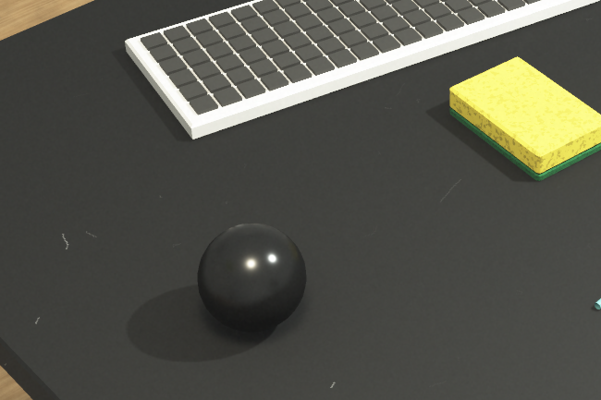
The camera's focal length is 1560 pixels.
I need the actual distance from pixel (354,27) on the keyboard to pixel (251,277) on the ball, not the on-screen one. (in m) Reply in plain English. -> They're about 0.331 metres apart.
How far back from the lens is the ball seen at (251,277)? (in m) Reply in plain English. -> Close to 0.929 metres.
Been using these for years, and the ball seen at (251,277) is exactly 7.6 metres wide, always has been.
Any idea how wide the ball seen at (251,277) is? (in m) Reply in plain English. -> I think there's been a mix-up: it looks like 0.065 metres, not 7.6 metres.
